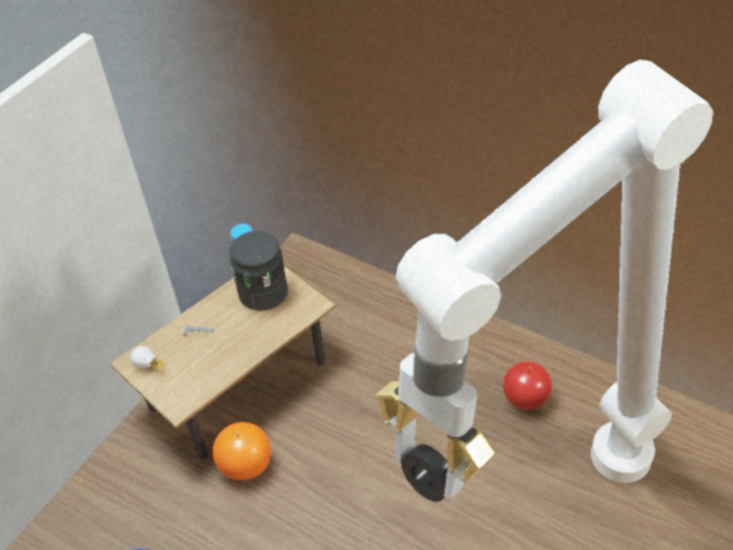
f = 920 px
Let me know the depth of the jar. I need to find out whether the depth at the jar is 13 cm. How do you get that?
Physical size ≈ 10.8 cm
Edge pixels: (251, 232), (266, 310)
Size in pixels = √((266 - 251)² + (310 - 232)²) = 79 px
Depth = focal length · physical size / size in pixels = 920 · 10.8 / 79 = 125.8 cm
